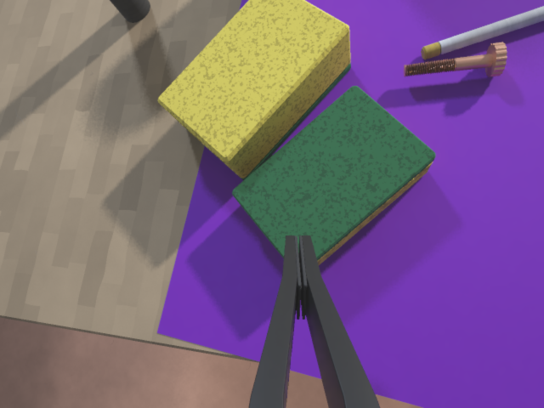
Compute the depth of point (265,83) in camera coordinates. 0.208 metres, roughly.
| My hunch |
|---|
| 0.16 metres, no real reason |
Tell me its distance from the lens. About 0.208 metres.
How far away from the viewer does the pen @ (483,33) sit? That's 0.216 metres.
